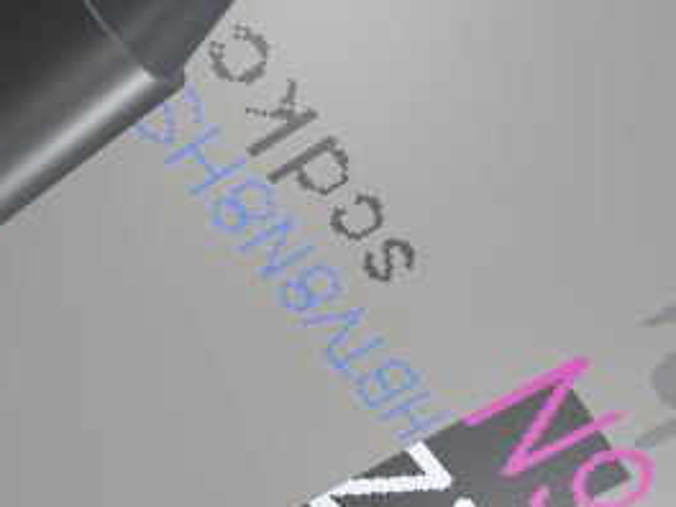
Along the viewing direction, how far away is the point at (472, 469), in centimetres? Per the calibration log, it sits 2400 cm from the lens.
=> It looks closer to 13.8 cm, so I'd double-check that 2400 cm.
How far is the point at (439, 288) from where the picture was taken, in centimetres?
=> 12.4 cm.
